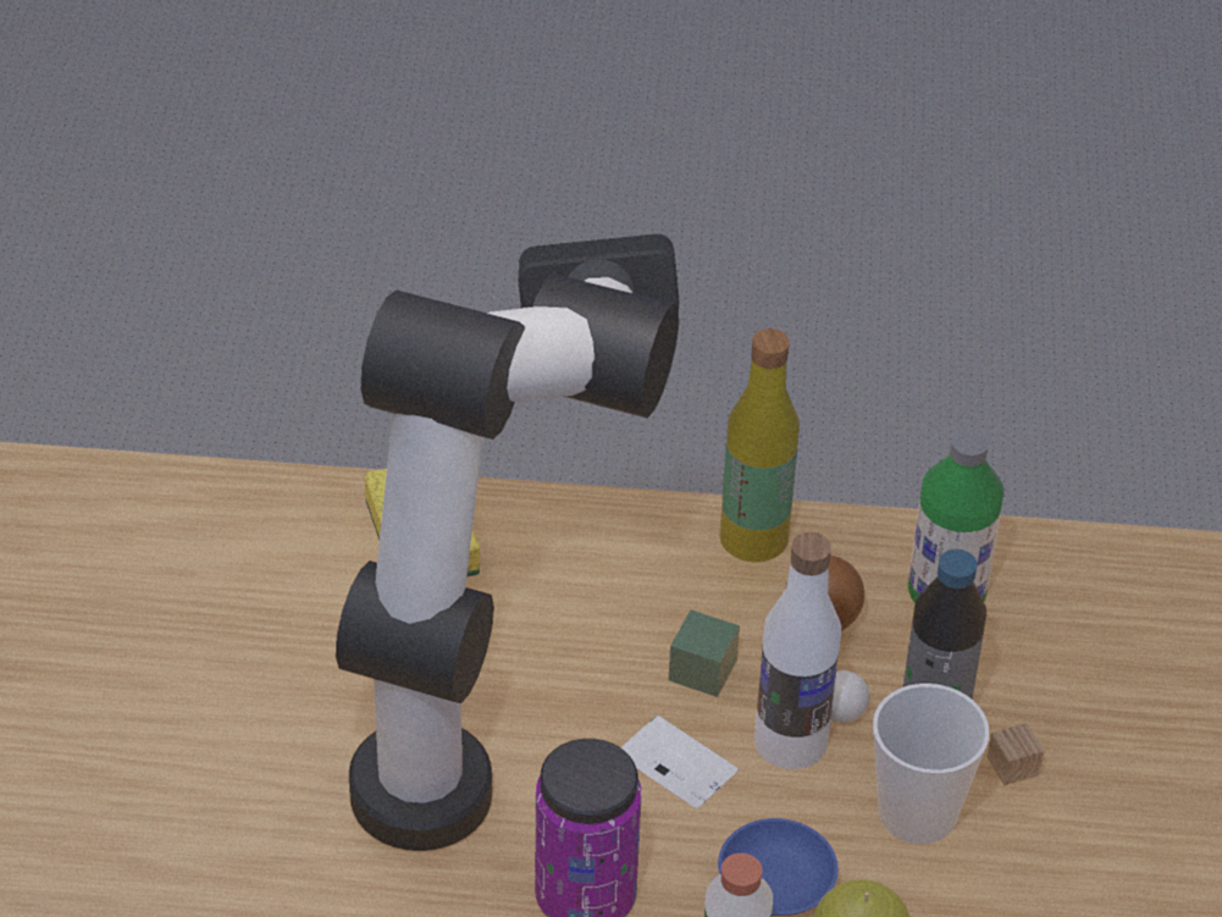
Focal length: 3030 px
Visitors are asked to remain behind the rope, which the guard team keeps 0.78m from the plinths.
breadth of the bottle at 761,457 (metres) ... 0.06
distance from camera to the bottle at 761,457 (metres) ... 2.51
